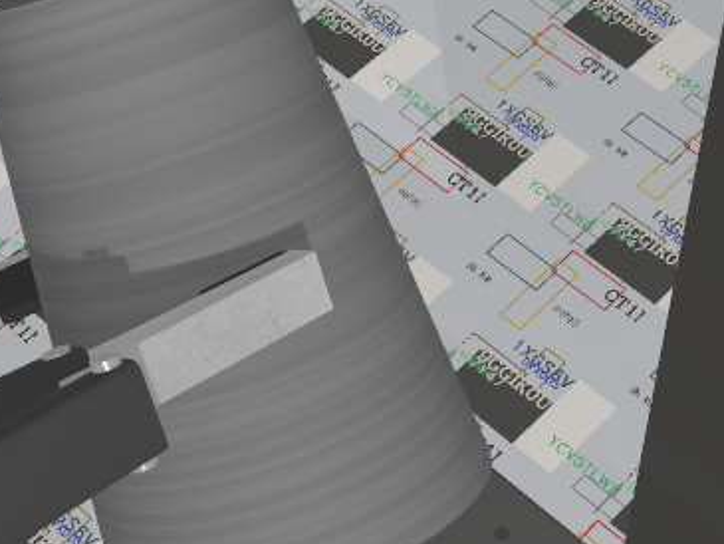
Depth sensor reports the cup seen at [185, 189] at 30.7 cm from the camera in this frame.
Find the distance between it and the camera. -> 30.7 cm.
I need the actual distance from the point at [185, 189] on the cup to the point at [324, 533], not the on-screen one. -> 6.5 cm.
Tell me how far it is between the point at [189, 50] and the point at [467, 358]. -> 139.2 cm.
